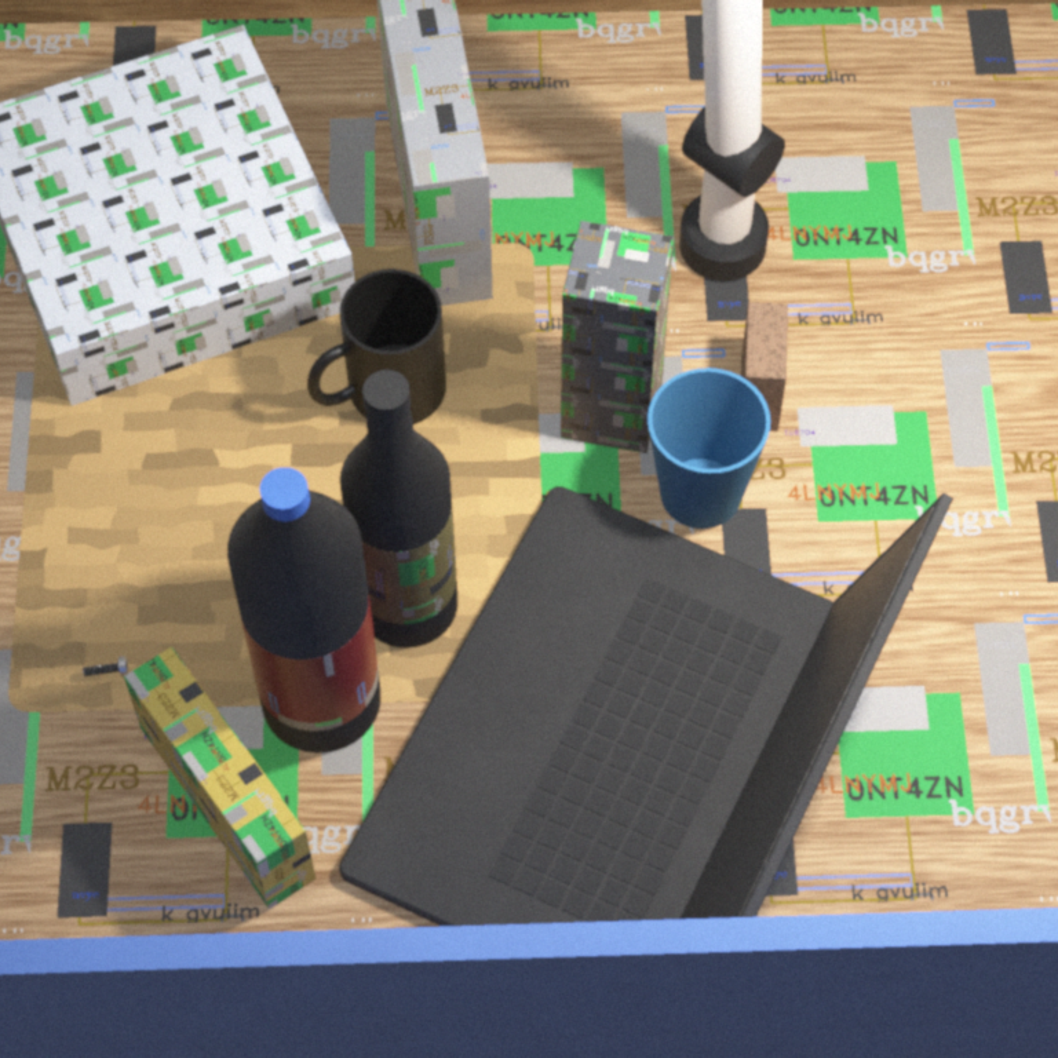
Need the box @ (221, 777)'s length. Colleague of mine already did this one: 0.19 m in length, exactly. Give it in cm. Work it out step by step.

Actual span: about 19.0 cm (given)
Answer: 19.0 cm
